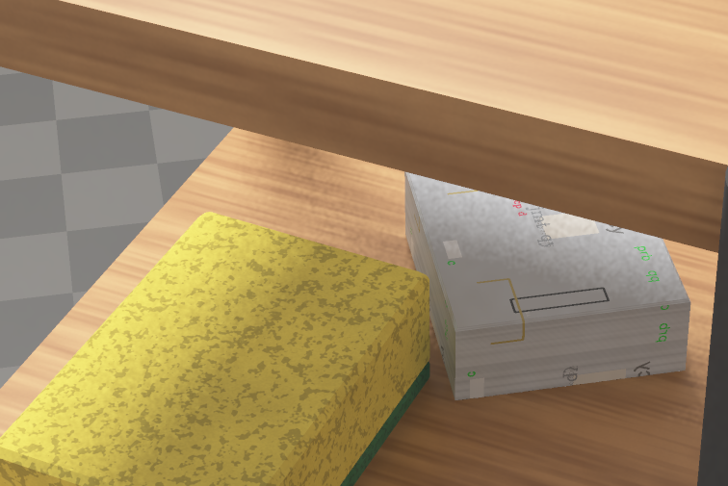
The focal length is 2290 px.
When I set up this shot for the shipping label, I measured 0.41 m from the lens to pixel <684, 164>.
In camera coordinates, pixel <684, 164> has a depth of 0.41 m.
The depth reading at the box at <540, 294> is 0.81 m.
